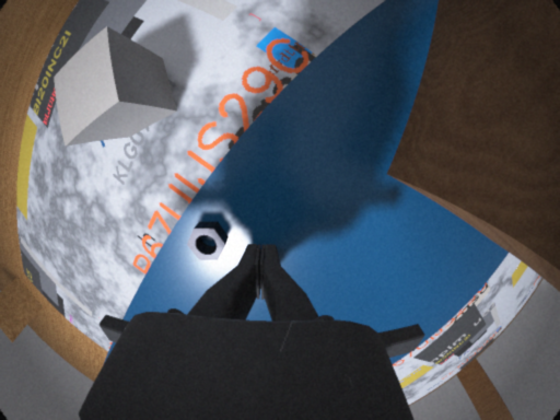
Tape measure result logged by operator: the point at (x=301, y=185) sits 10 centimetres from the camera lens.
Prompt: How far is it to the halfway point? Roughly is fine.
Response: 5 centimetres

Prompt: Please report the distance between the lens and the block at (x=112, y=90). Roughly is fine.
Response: about 4 centimetres

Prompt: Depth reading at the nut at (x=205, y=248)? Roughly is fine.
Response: about 10 centimetres

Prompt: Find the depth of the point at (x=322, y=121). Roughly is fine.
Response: about 9 centimetres

